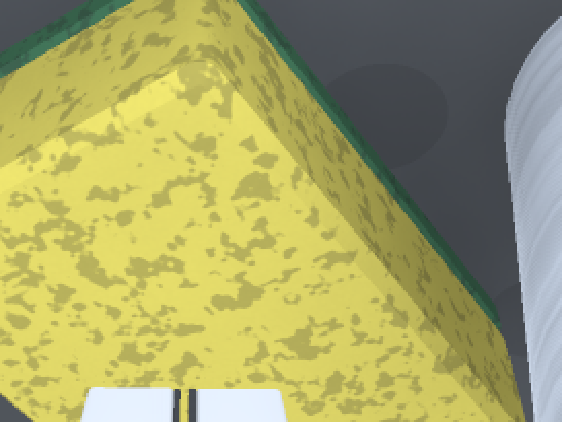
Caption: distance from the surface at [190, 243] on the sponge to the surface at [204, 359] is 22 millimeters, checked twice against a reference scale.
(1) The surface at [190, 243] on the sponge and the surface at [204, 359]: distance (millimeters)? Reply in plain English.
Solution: Straight line: 22 millimeters.
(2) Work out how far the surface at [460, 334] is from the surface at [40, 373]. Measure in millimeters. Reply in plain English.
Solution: I get 60 millimeters.
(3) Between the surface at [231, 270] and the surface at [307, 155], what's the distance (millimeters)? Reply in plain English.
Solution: It comes to 18 millimeters.
